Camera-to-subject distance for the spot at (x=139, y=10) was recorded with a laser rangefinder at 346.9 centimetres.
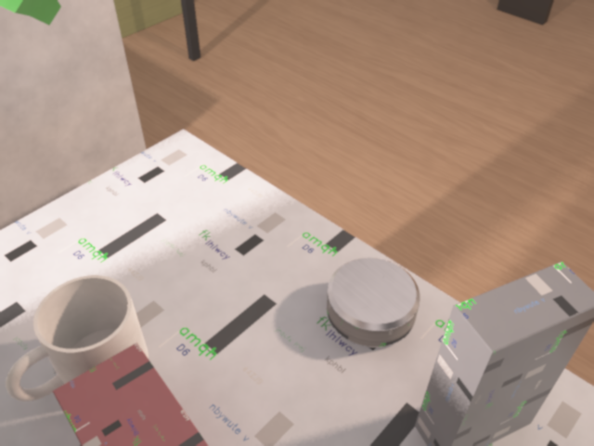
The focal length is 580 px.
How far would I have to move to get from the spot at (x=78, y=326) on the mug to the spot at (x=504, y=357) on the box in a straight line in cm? Approximately 47.2 centimetres
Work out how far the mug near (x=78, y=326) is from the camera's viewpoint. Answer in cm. Approximately 67.7 centimetres
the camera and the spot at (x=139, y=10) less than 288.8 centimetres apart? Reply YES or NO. NO
